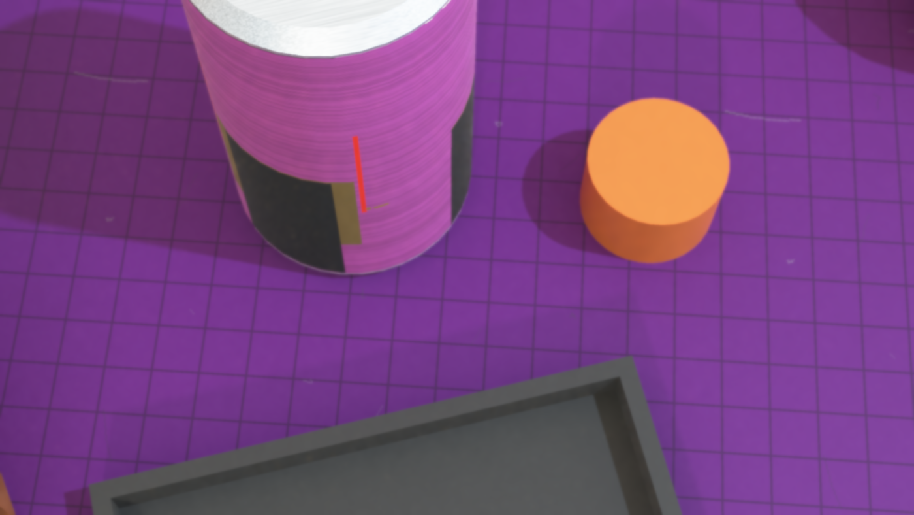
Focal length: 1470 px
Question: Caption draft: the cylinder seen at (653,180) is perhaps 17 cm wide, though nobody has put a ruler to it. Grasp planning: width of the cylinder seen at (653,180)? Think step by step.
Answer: Distance from the camera ≈ 39.1 cm
Edge pixels: (586, 155), (717, 205)
Apparent span = sqrt((717 - 586)^2 + (205 - 155)^2) = 140 px
Physical span = distance from the camera * apparent span / focal length = 39.1 * 140 / 1470 = 3.7 cm
